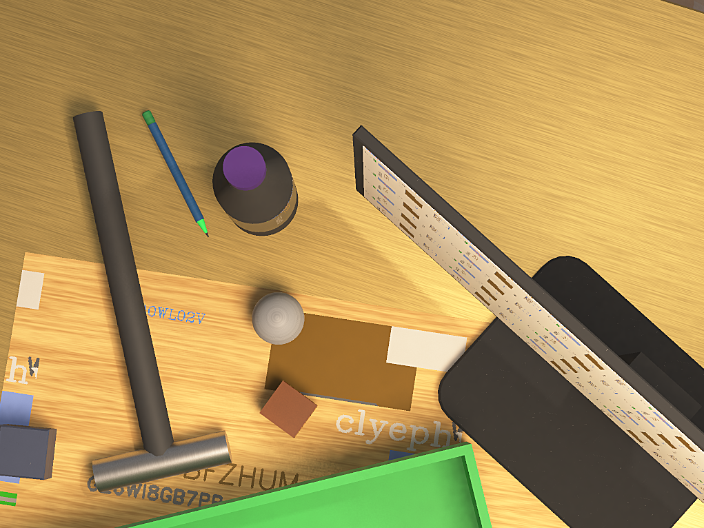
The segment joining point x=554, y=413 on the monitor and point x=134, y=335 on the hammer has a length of 13.7 inches.
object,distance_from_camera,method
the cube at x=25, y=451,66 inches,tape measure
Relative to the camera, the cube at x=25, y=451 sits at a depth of 66 inches.
